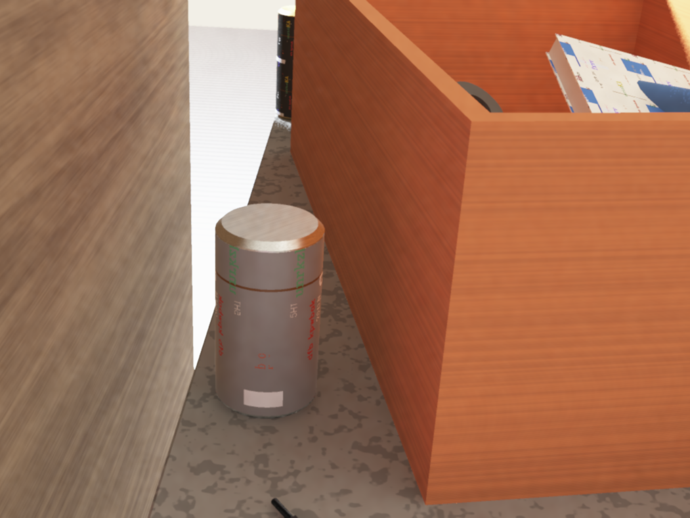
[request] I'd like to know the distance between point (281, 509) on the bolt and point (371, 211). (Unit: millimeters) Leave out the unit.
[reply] 221
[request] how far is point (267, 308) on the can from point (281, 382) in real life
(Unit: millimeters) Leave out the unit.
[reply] 53
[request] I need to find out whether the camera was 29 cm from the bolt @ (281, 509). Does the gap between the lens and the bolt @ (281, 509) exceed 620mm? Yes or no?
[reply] no
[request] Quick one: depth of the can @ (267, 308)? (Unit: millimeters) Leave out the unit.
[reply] 535
